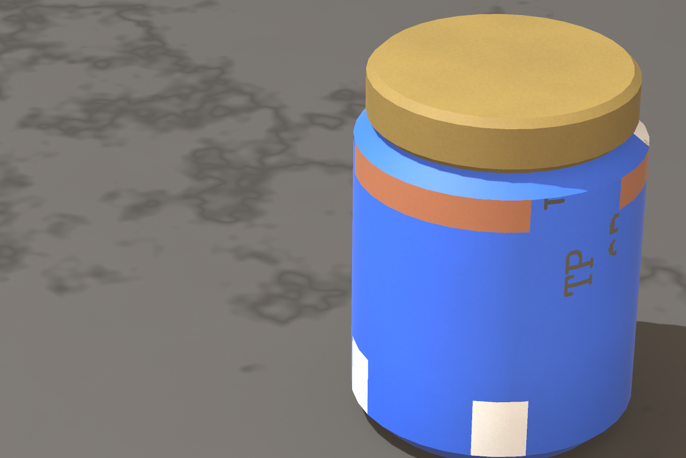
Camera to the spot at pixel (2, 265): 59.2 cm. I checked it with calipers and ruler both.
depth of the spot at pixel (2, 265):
59.2 cm
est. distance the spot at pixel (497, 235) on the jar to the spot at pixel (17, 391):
12.4 cm
